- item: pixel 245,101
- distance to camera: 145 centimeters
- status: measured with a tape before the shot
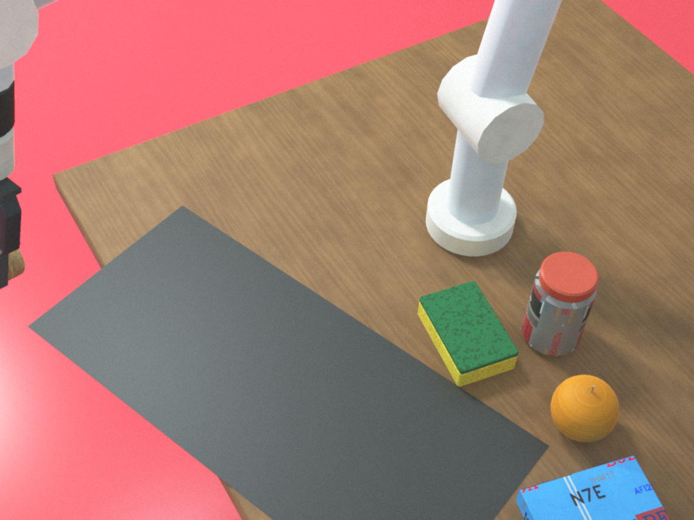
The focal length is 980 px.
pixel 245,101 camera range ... 145 centimeters
